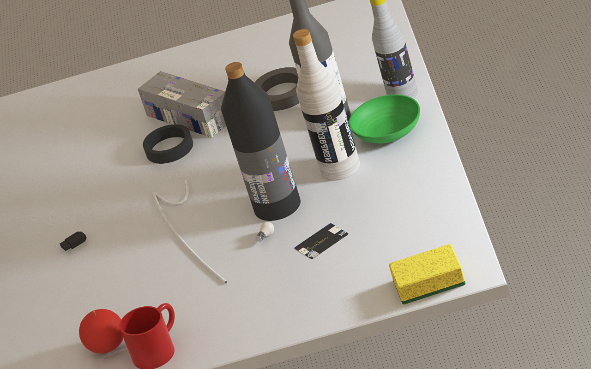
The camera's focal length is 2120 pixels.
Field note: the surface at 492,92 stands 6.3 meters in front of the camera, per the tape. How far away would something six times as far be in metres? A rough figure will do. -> 37.8 meters.
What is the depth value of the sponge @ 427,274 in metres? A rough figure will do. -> ~4 meters.
